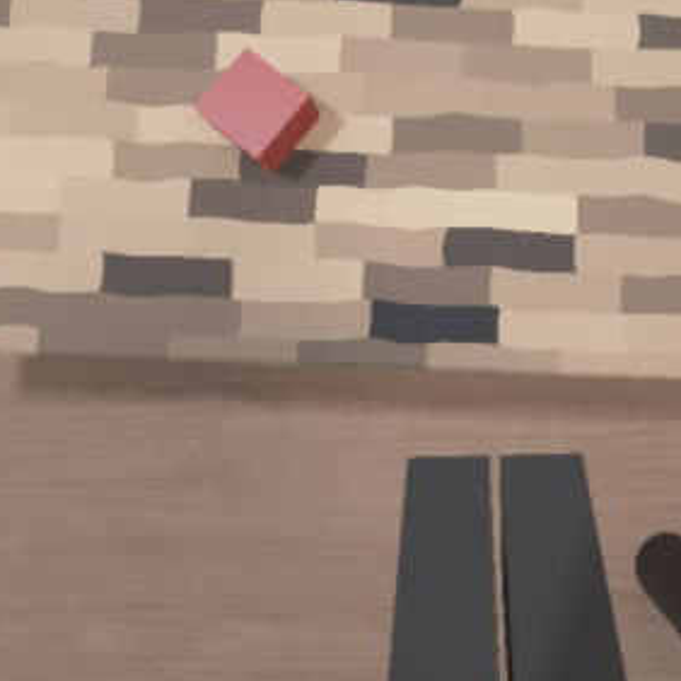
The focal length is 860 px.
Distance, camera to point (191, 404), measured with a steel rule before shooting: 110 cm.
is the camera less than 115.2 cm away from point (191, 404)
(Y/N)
Y
